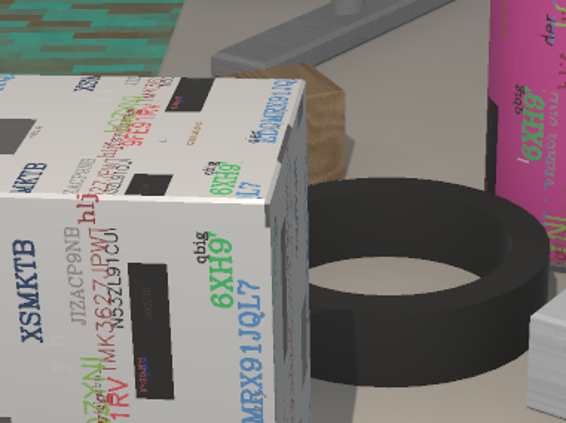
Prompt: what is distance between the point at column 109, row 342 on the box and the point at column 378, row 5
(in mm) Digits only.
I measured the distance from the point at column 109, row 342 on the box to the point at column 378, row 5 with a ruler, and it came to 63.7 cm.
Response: 637

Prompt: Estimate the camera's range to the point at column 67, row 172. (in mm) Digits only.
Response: 452

